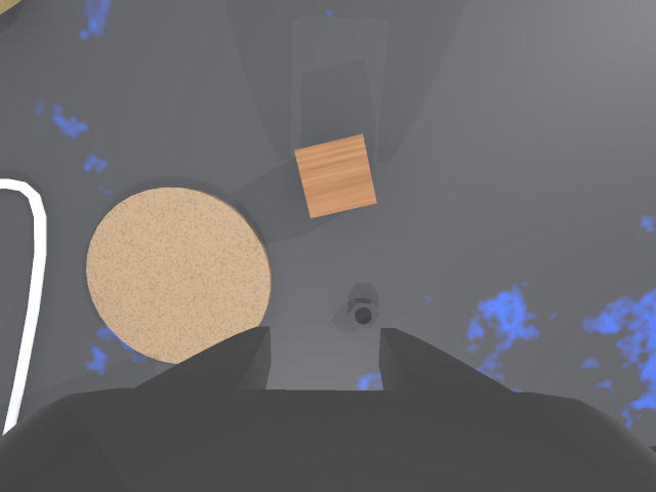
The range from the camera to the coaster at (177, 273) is 16.7 cm.
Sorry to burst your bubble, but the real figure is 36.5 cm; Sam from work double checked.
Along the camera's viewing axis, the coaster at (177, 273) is 36.5 cm out.
